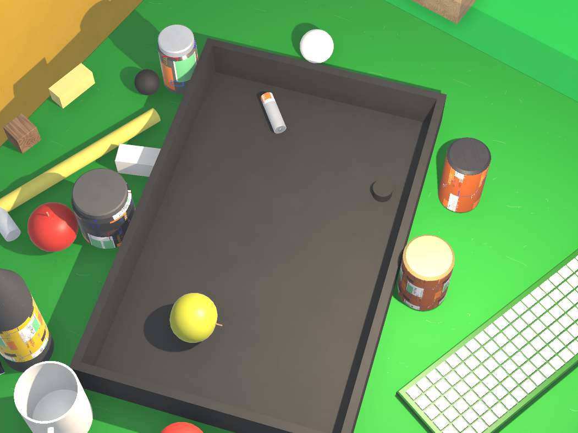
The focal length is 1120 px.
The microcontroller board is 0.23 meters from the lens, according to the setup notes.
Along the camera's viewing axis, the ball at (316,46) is 1.85 meters out.
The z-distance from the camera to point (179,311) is 1.6 meters.
